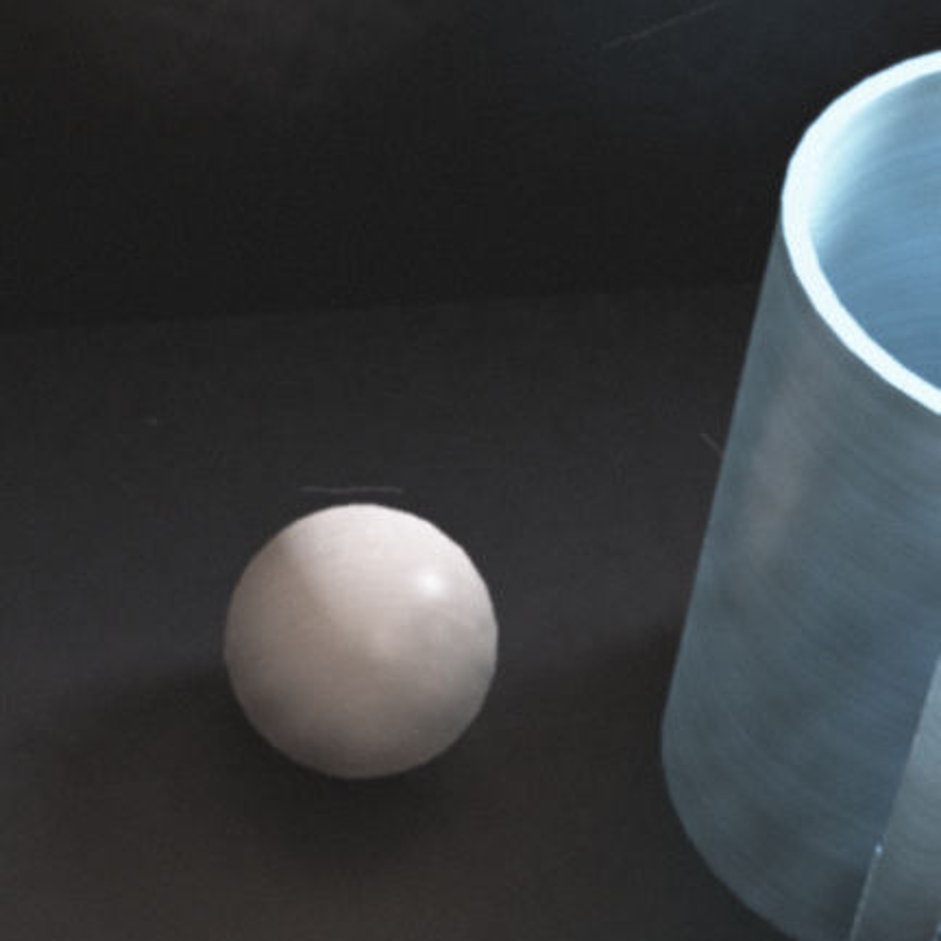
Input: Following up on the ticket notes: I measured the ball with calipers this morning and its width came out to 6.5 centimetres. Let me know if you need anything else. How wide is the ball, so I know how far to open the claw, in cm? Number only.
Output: 6.5
